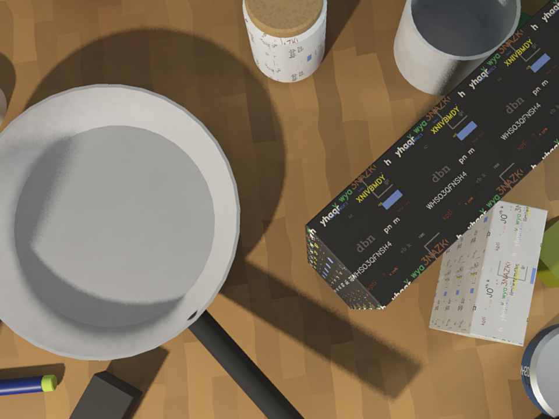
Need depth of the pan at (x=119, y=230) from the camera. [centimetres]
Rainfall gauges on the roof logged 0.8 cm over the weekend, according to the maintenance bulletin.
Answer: Roughly 67 cm
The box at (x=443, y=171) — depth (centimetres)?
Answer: Roughly 37.1 cm
